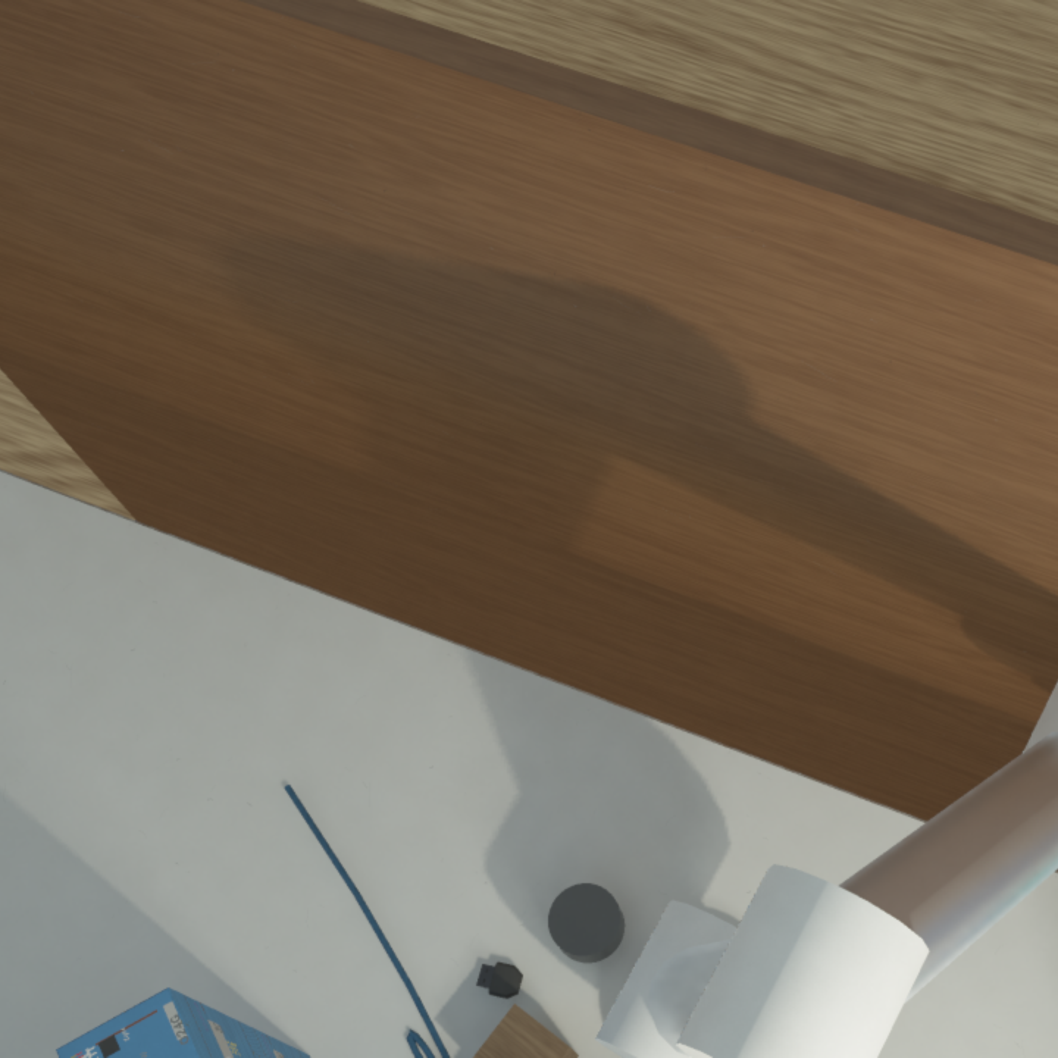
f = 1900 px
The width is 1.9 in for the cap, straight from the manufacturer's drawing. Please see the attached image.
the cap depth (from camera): 46 in.
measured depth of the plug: 46.2 in.
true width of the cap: 1.9 in.
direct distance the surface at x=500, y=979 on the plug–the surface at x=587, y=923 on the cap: 2.6 in.
